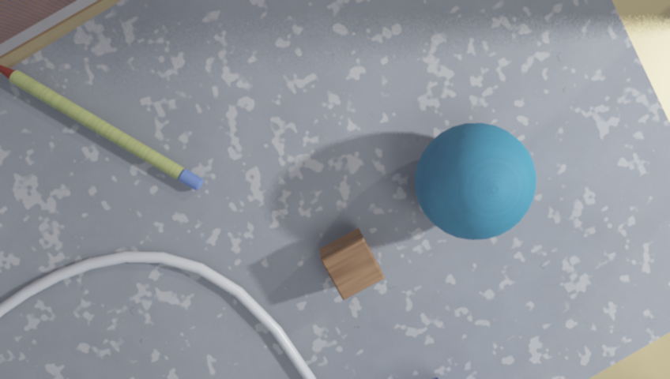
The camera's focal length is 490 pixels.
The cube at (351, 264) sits 24.5 cm from the camera.
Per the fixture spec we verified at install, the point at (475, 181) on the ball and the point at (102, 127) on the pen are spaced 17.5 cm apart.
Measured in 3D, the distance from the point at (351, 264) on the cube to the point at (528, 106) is 12.2 cm.
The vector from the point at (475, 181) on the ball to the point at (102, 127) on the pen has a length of 17.5 cm.
